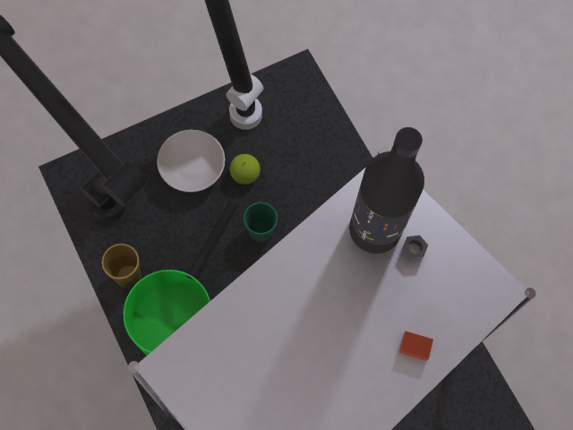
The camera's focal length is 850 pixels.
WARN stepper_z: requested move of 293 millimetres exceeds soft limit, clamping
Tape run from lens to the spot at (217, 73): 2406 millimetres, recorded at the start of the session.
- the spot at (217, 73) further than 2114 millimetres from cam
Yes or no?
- Yes
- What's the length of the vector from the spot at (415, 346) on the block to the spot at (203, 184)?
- 686 millimetres
